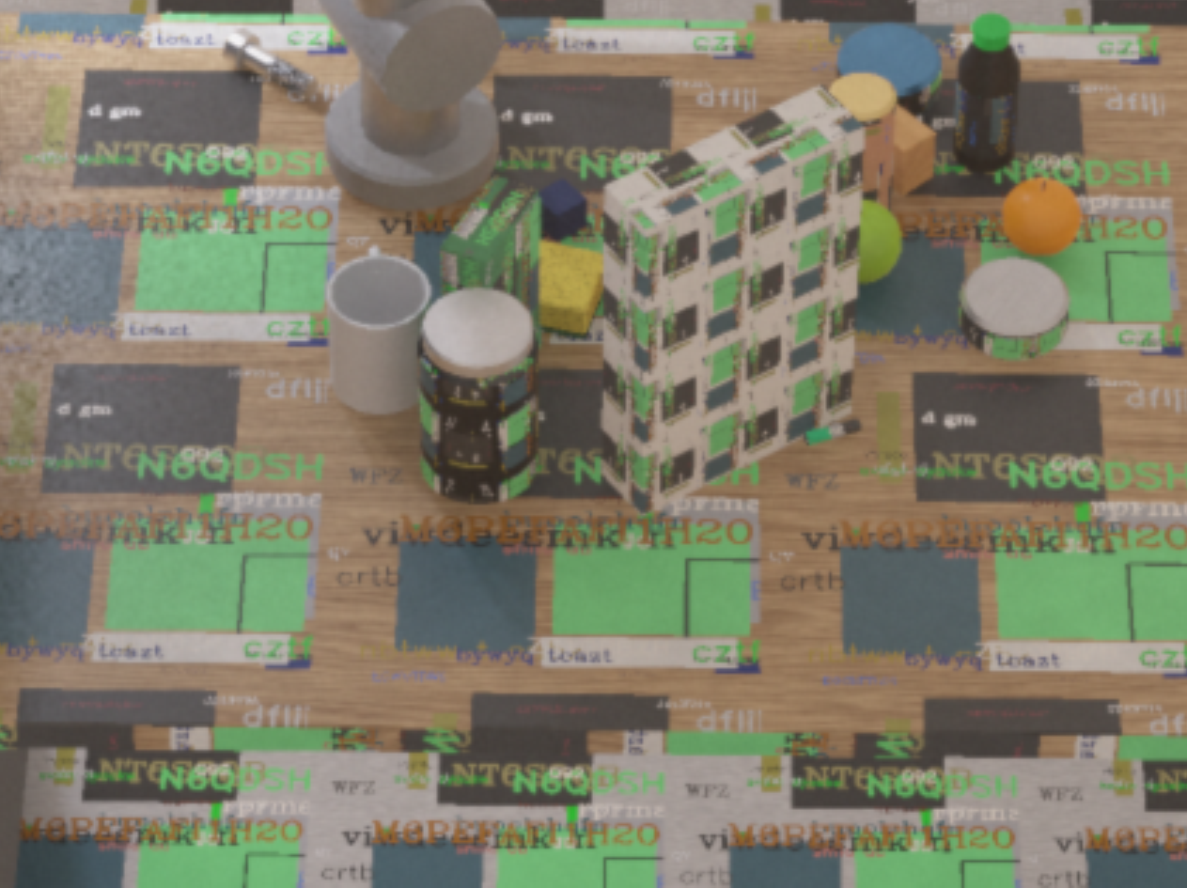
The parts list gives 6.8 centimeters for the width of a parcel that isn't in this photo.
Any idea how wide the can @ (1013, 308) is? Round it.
~8 centimeters.
